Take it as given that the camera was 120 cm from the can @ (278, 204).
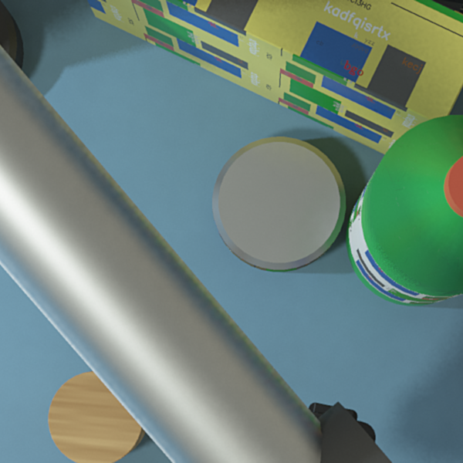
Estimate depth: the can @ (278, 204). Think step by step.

Distance ≈ 120.0 cm (as stated)
Answer: 120.0 cm
